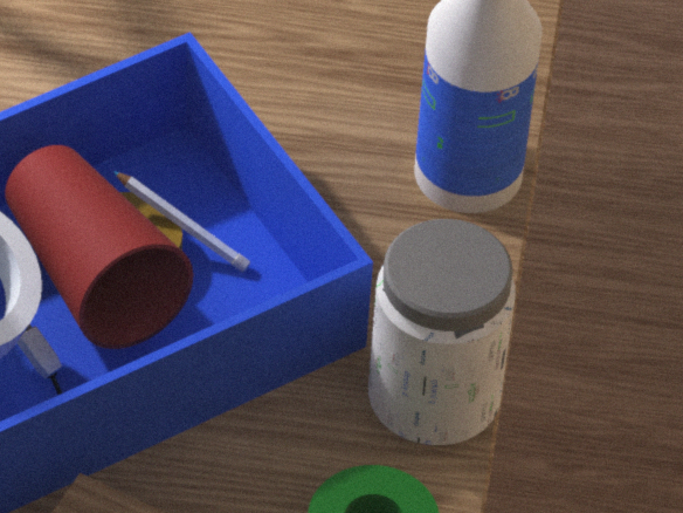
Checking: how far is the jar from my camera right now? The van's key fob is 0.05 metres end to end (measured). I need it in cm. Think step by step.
Actual span ≈ 12.8 cm
Opposite edges: (424, 442), (455, 220)
Apparent span = sqrt((455 - 424)^2 + (442 - 220)^2) = 224 px
Focal length ≈ 2930 px
Distance from the camera = focal length * actual span / apparent span = 2930 * 12.8 / 224 = 167.4 cm
